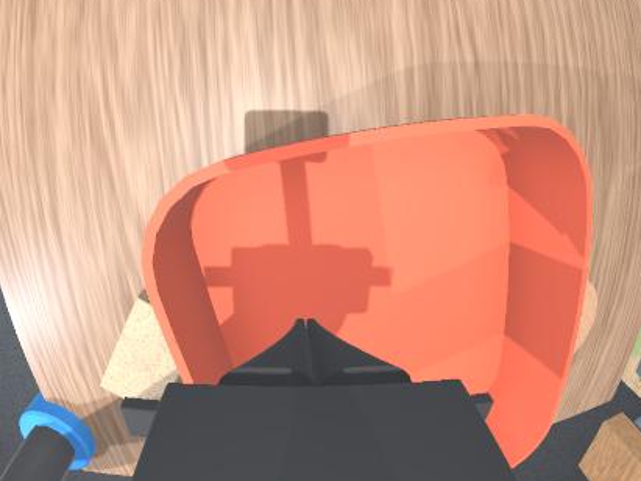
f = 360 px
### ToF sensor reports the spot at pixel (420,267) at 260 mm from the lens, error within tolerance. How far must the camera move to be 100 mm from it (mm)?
160 mm.

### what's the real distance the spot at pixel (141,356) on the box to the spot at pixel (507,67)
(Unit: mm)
354 mm.

